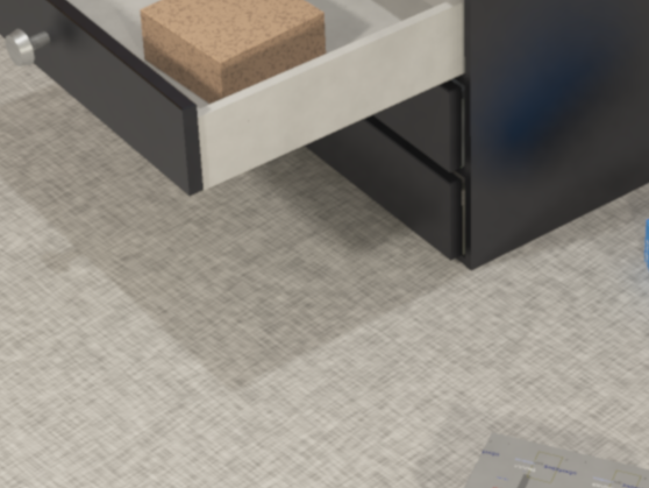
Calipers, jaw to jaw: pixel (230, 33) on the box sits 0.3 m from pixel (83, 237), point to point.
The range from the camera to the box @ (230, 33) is 2.1 m.
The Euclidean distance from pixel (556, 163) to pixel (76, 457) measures 0.5 m.
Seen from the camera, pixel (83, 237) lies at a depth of 2.3 m.
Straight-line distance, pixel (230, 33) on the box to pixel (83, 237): 0.3 m.
